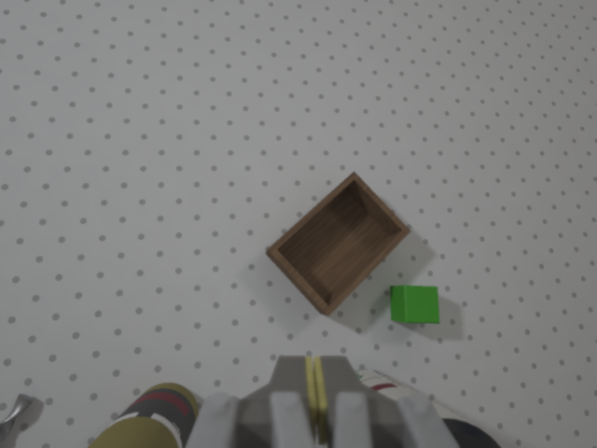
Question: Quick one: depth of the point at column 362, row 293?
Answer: 0.267 meters

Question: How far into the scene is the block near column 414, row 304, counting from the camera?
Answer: 0.243 meters

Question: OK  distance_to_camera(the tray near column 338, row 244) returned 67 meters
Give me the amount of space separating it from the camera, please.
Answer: 67 meters can't be right. It looks like about 0.269 meters.

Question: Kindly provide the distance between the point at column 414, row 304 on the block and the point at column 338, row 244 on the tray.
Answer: 0.074 meters

